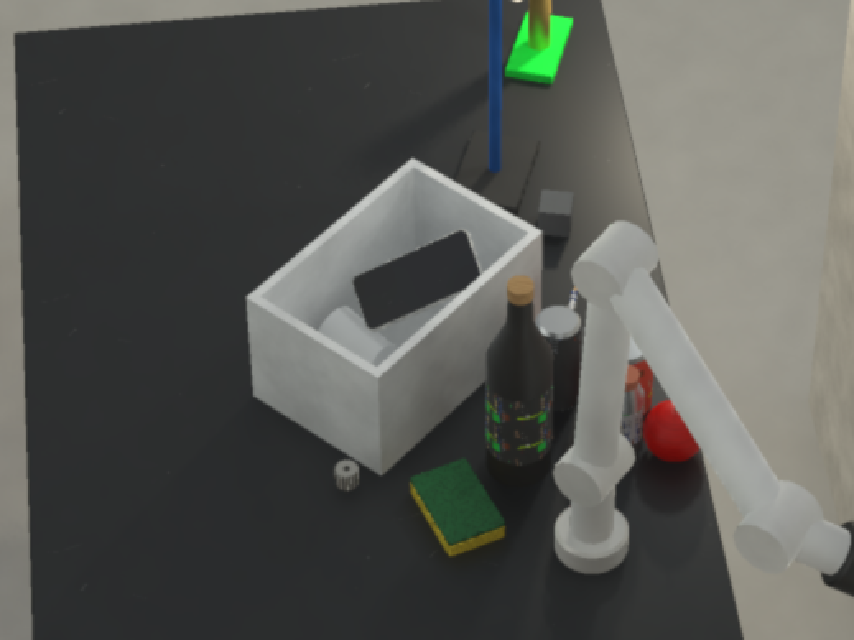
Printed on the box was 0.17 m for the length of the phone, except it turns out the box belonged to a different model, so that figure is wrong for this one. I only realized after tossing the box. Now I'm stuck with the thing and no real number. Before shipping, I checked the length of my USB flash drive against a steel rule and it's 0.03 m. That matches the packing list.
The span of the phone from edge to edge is 0.07 m.
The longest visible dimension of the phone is 0.16 m.
